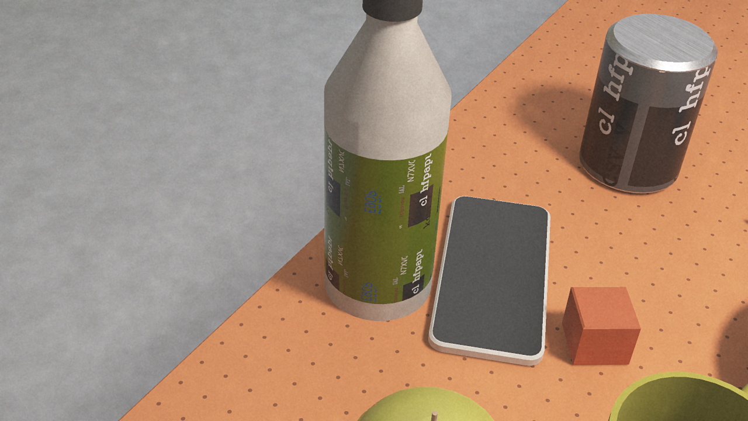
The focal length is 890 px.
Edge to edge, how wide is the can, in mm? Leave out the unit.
72
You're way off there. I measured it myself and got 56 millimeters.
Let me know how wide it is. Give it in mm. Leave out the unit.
56
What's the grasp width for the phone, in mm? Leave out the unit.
53
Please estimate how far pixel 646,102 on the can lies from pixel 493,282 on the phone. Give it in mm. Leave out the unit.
125
